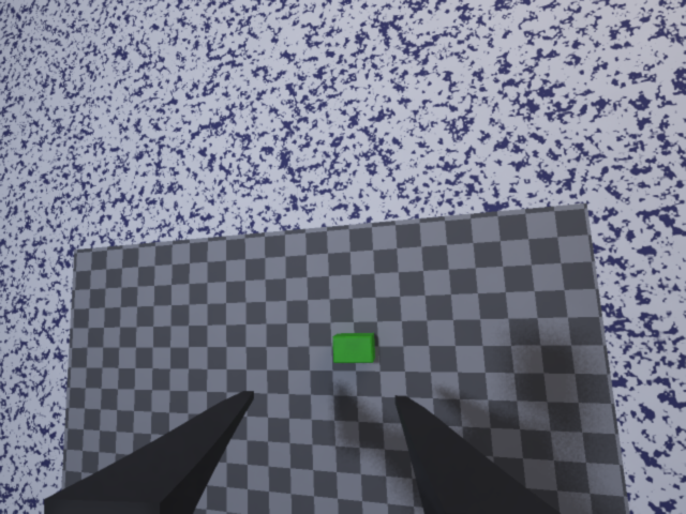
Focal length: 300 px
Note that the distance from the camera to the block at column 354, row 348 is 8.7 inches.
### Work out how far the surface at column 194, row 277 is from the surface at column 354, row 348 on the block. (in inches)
Around 6.5 inches

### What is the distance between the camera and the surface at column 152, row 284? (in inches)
Around 11.2 inches

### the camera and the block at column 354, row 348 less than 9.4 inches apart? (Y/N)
Y

